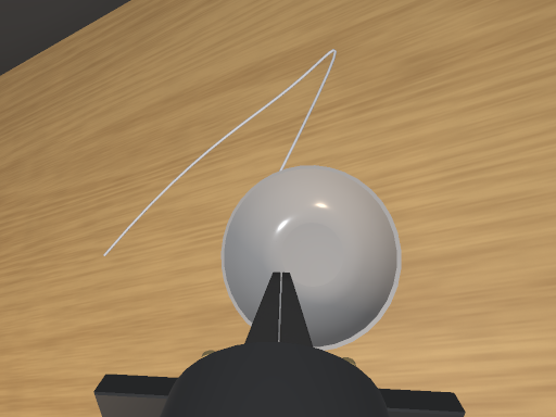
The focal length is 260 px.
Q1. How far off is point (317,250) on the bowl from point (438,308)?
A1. 10.9 centimetres

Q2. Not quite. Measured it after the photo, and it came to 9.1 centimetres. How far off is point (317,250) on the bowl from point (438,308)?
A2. 9.1 centimetres

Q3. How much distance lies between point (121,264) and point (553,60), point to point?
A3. 41.1 centimetres

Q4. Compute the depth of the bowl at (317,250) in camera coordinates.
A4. 20.9 centimetres

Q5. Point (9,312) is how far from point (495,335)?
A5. 49 centimetres

